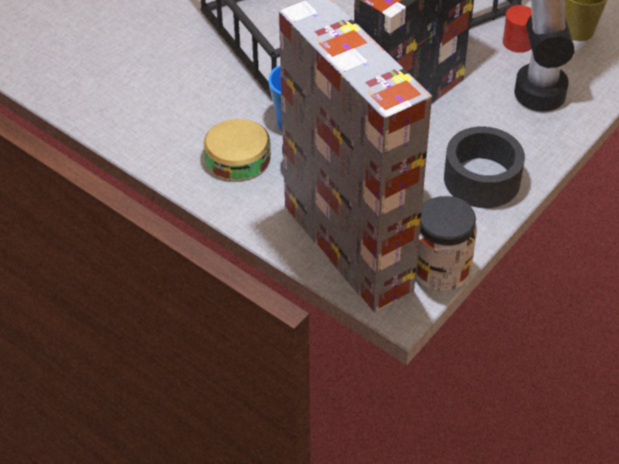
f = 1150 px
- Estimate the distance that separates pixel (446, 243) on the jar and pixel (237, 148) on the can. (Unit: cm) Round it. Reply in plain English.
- 32 centimetres or so.
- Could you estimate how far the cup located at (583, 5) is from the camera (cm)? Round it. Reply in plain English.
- About 165 centimetres from the camera.
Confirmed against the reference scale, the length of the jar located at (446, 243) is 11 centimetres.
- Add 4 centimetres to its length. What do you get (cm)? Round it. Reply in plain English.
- It works out to 15 centimetres.
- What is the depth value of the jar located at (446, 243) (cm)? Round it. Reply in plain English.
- 129 centimetres.
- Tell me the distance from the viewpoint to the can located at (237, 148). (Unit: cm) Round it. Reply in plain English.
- 145 centimetres from the camera.
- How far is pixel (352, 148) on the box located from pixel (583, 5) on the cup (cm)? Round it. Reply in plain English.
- It comes to 58 centimetres.
